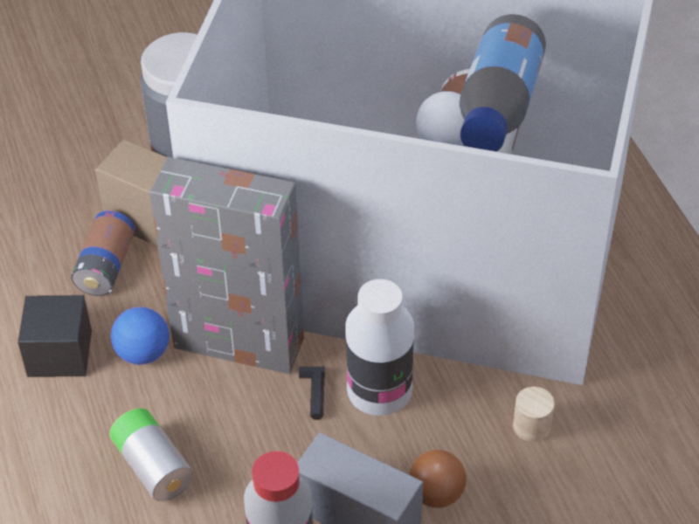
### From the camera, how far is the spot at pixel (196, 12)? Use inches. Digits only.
57.2

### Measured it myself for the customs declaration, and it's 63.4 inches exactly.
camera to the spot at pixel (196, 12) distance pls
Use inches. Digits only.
63.4

